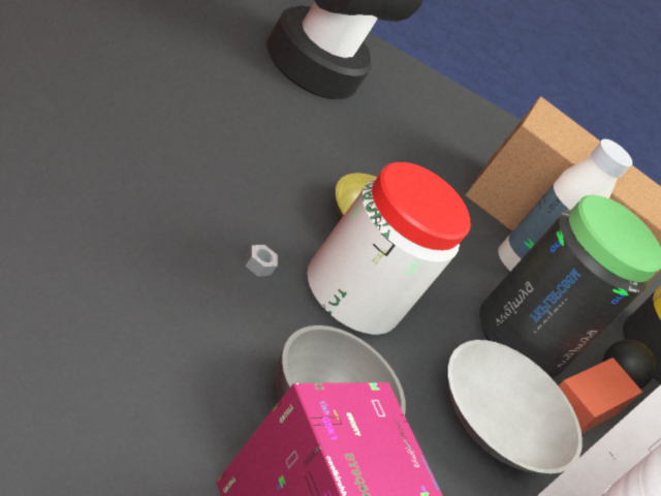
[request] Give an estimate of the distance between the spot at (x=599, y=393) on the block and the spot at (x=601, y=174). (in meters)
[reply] 0.172 meters or so.
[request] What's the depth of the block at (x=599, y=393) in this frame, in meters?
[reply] Its depth is about 0.786 meters.
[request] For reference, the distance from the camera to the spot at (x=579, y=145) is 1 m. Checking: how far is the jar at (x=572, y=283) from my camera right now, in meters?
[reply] The camera is 0.807 meters from the jar at (x=572, y=283).
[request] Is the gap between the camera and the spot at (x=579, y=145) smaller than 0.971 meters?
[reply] No.
